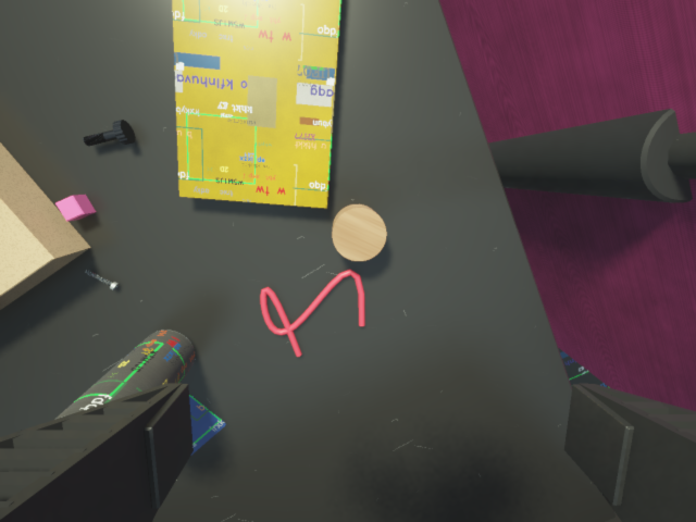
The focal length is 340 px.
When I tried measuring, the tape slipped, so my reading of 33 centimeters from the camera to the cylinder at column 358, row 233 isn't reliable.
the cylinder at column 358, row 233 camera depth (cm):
29.9
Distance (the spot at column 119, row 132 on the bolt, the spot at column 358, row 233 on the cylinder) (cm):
21.5
